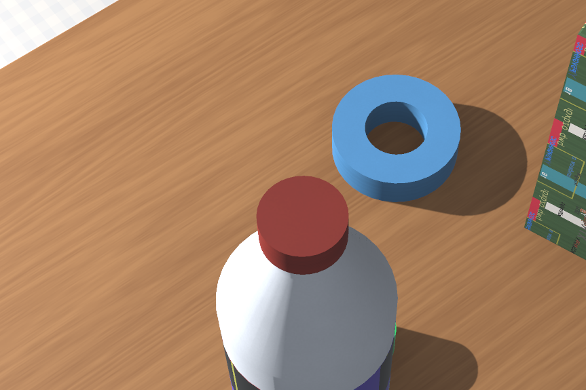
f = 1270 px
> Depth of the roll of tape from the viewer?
65.6 centimeters
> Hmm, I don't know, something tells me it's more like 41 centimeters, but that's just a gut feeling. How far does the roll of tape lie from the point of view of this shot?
65.6 centimeters
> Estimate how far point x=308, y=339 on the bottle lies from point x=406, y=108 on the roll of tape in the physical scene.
24.6 centimeters
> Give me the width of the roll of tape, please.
6.4 centimeters
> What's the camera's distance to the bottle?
43.9 centimeters
